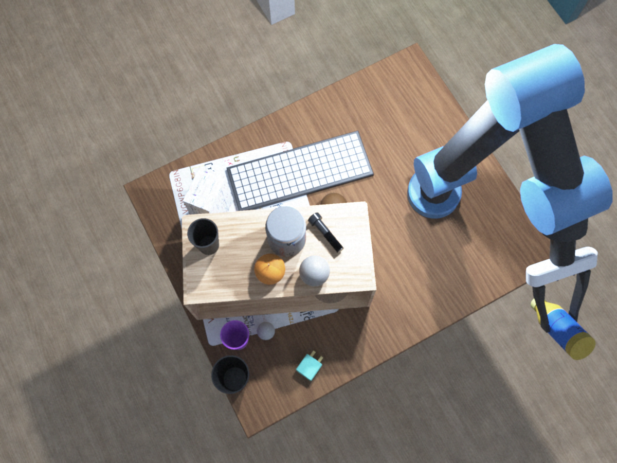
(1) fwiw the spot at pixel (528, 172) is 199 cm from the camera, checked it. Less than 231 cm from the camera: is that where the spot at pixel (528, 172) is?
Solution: Yep.
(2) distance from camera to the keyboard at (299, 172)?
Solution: About 126 cm.
